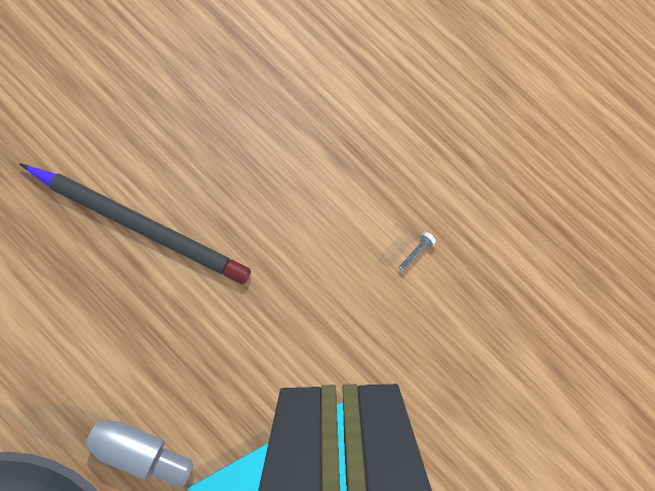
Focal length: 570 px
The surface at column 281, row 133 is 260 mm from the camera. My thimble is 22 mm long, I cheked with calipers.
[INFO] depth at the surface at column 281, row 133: 260 mm
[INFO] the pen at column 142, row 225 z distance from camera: 235 mm
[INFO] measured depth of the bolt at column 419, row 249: 250 mm
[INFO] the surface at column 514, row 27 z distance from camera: 289 mm
